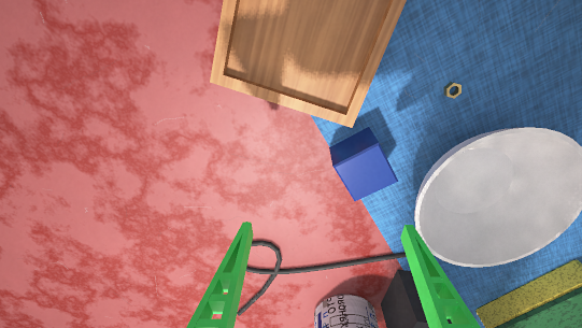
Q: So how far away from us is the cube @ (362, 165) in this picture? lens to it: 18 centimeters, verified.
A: 18 centimeters.
